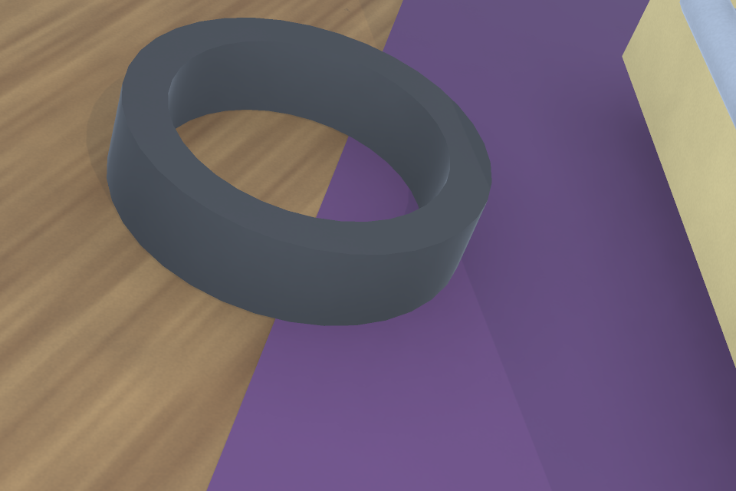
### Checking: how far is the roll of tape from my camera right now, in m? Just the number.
0.29

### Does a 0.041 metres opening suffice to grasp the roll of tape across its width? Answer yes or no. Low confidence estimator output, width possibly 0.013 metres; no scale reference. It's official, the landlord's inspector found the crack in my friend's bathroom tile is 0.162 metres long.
no

